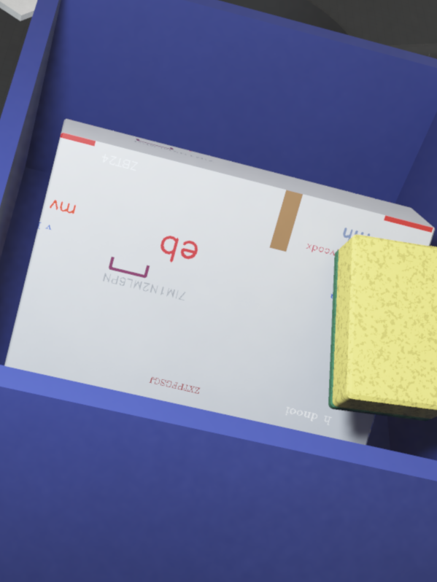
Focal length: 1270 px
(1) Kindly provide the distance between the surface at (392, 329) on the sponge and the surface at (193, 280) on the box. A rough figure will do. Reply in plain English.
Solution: Somewhere around 11cm.
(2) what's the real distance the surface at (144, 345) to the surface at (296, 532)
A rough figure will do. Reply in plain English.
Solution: I'd say 15cm.
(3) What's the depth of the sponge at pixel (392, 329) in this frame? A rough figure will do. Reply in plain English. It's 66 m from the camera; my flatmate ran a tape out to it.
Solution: 66 m can't be right. It looks like about 66cm.
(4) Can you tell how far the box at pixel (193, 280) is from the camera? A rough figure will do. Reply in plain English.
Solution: Its depth is about 70cm.
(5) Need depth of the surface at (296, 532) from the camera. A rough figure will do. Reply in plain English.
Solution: Approximately 61cm.
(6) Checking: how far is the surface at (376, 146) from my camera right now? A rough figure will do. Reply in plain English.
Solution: I'd say 92cm.
